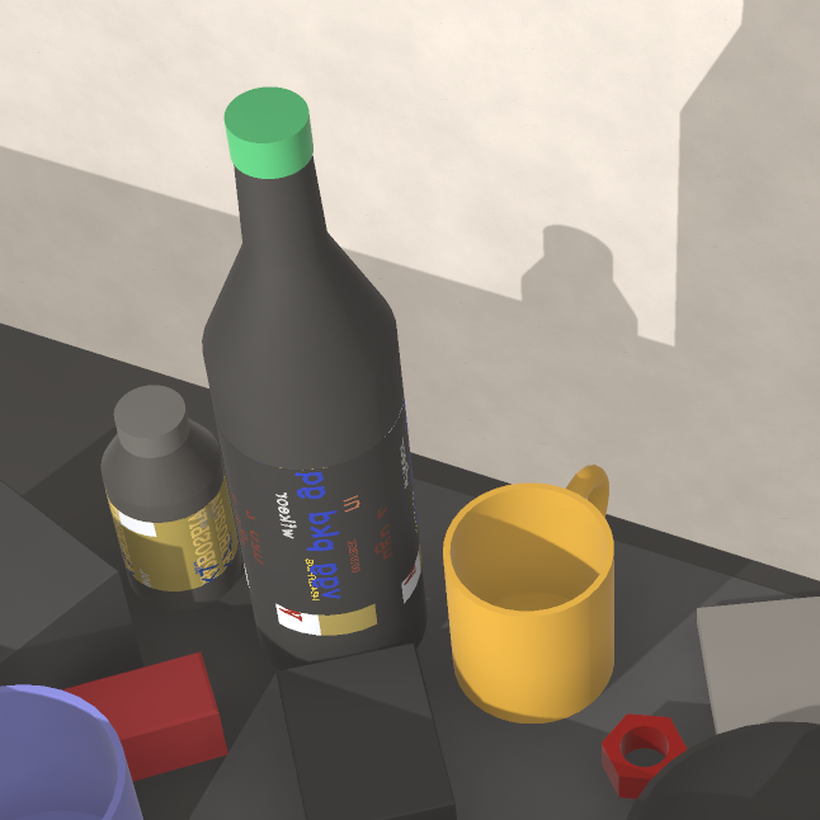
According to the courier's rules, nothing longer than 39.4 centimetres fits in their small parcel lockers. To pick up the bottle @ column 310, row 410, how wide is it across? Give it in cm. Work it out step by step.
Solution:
Depth ≈ 95.1 cm
Edge pixels: (209, 388), (399, 358)
Size in pixels = √((399 − 209)² + (388 − 358)²) = 192 px
Focal length ≈ 2450 px
Real size = depth × size in pixels / focal length = 95.1 × 192 / 2450 = 7.5 cm
